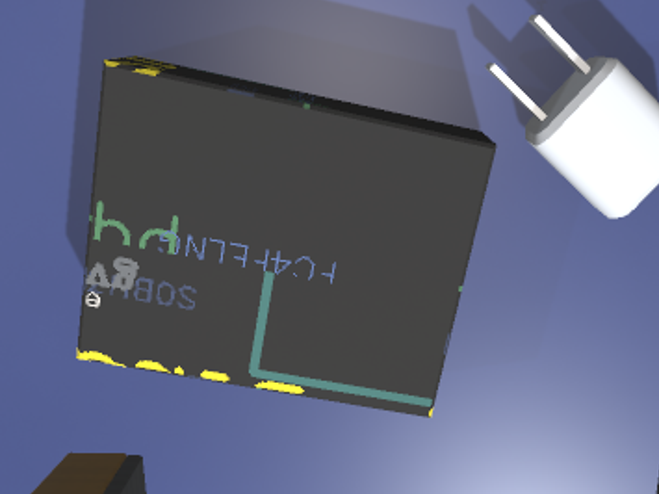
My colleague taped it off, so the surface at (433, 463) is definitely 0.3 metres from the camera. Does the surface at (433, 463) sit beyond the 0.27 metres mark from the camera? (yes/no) yes
